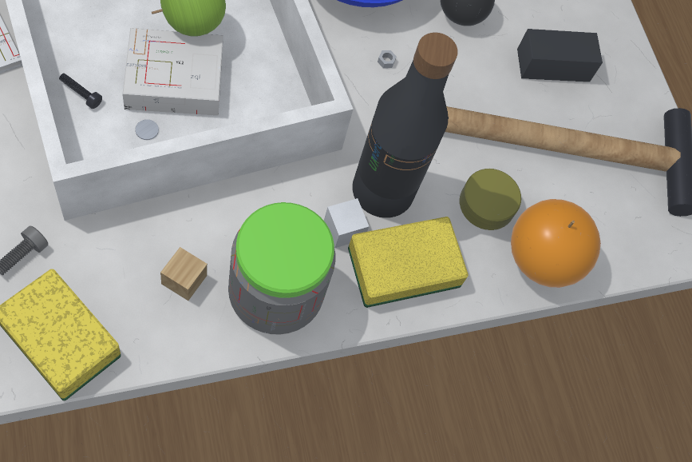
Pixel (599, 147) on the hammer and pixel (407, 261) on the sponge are 23.8 cm apart.
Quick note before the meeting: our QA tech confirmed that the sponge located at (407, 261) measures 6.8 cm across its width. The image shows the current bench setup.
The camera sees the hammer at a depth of 98.4 cm.
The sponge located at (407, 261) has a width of 6.8 cm.
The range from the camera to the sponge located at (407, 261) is 88.2 cm.
